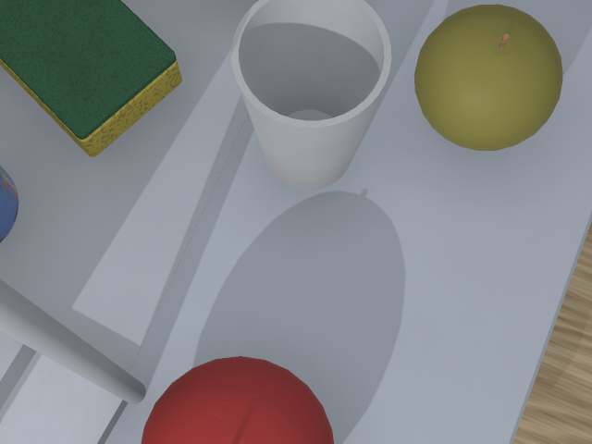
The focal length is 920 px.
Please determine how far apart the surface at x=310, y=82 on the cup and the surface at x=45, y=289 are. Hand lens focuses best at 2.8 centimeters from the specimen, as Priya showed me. Roughly 16.5 centimeters
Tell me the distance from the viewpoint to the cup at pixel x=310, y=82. Roughly 45.3 centimeters
